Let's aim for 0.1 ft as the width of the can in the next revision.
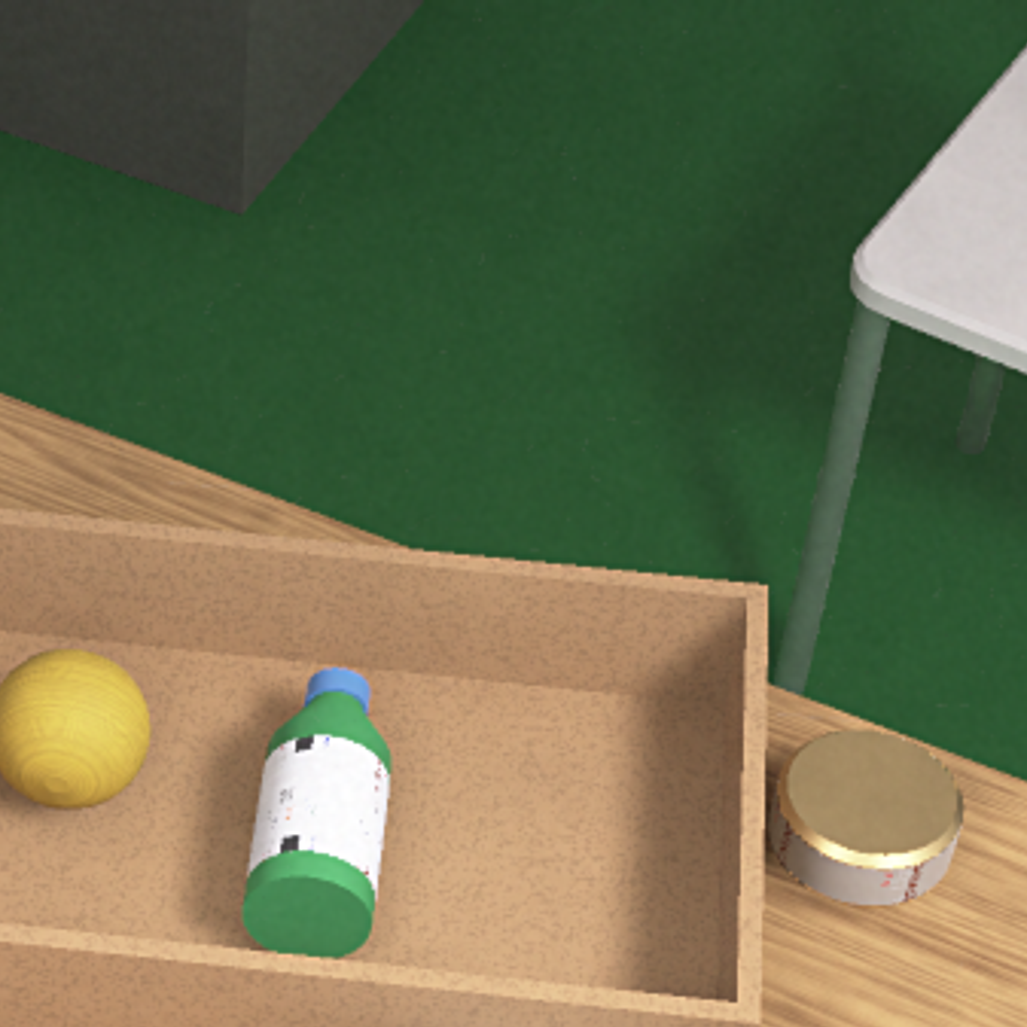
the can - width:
0.3 ft
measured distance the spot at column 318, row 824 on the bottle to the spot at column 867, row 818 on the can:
0.8 ft
